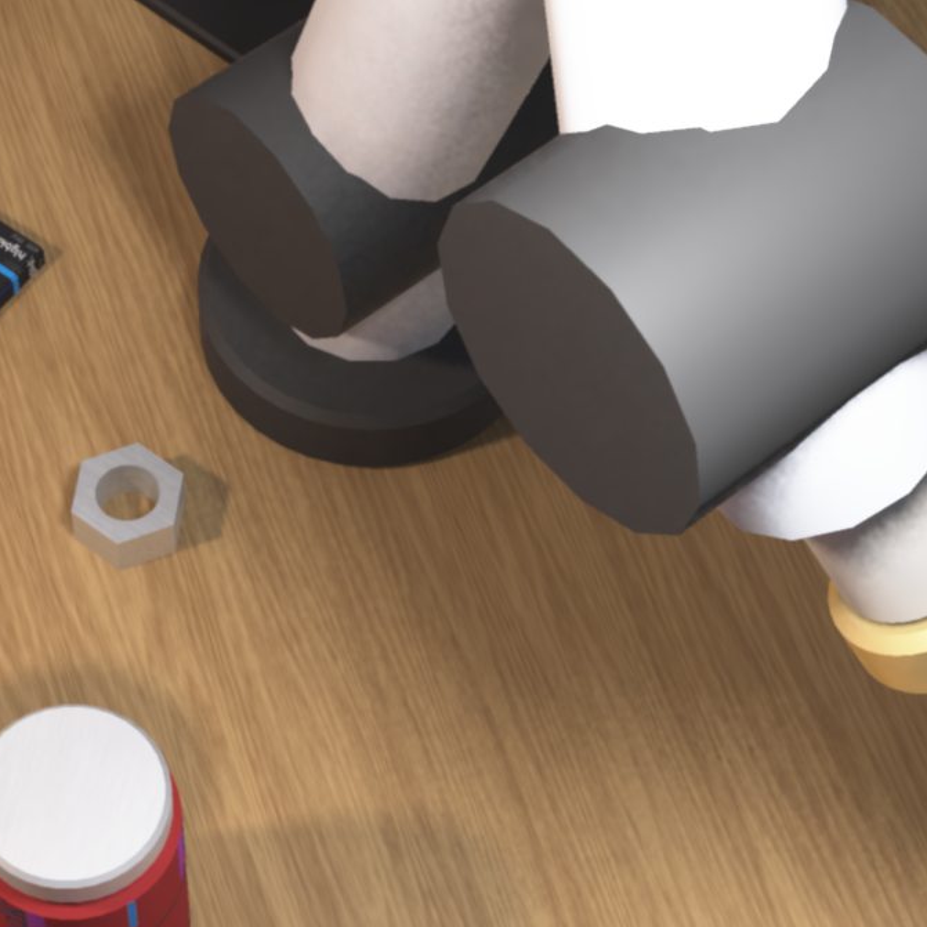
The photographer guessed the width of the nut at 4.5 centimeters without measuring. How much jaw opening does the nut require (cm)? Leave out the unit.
4
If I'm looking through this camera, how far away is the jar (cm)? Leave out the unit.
99.9
